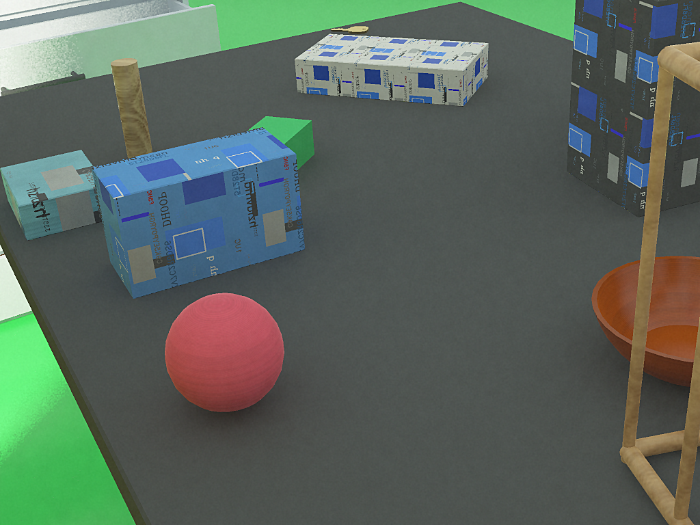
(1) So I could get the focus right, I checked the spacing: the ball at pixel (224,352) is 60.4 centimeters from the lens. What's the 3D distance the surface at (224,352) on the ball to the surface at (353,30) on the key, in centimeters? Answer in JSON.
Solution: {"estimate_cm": 89.8}
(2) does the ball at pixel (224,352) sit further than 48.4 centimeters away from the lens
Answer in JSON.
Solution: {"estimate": true}
